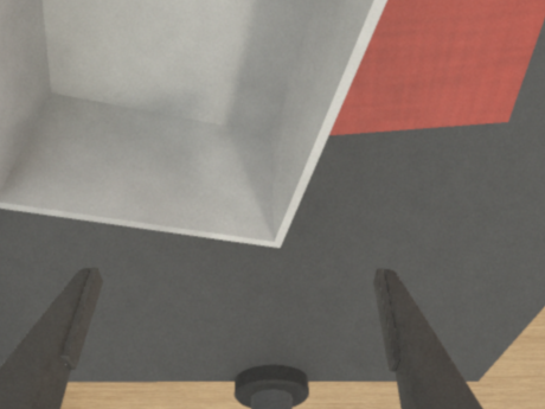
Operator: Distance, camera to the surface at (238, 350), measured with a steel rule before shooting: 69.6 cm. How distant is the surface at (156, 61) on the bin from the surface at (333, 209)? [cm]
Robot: about 22.3 cm
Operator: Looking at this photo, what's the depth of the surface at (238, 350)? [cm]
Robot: 69.6 cm
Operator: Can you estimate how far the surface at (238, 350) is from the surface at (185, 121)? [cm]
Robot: about 42.2 cm
